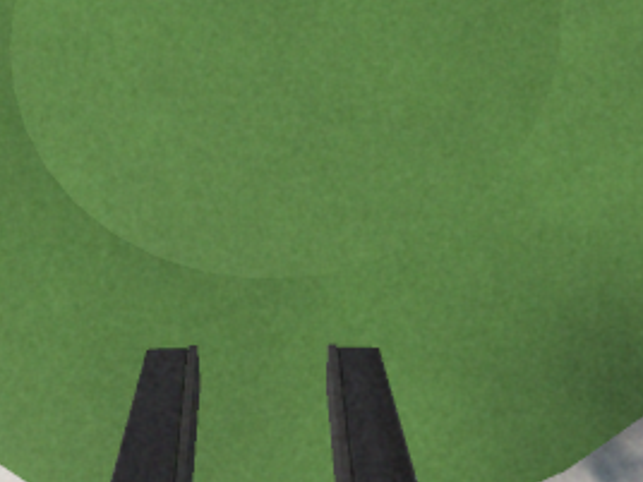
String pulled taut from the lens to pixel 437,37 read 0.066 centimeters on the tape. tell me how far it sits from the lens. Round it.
0.066 centimeters can't be right. It looks like about 20 centimeters.
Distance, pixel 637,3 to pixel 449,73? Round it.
5 centimeters or so.
